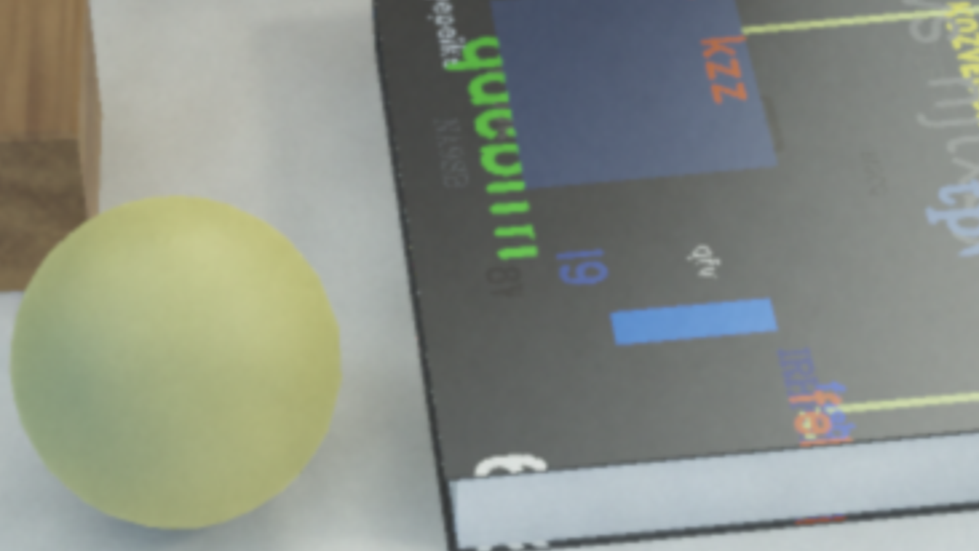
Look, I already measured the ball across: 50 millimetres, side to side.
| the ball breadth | 50 millimetres |
